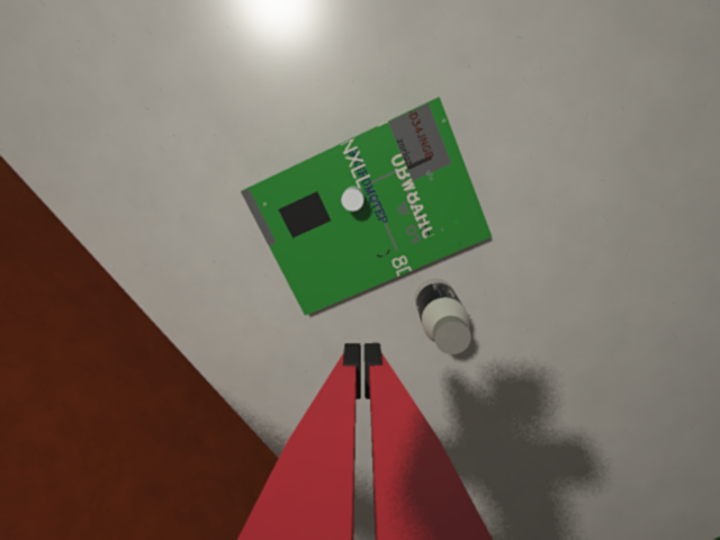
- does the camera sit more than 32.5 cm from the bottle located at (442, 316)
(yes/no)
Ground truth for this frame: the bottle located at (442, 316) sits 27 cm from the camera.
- no
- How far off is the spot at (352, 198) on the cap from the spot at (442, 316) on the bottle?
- The spot at (442, 316) on the bottle and the spot at (352, 198) on the cap are 9.7 cm apart.
